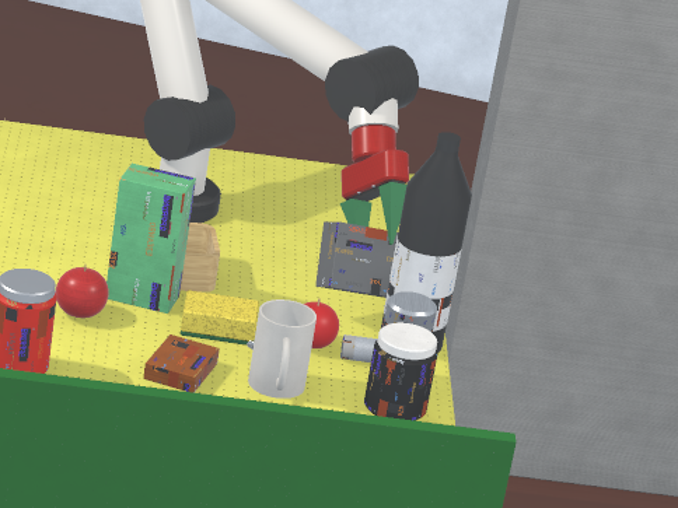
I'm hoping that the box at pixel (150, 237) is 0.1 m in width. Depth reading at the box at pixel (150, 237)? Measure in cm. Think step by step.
Actual size ≈ 9.9 cm
Opposite edges: (113, 233), (185, 243)
Size in the image = sqrt((185 - 113)^2 + (243 - 233)^2) = 73 px
Focal length ≈ 2680 px
Depth = focal length * actual size / size in the image = 2680 * 9.9 / 73 = 363.5 cm
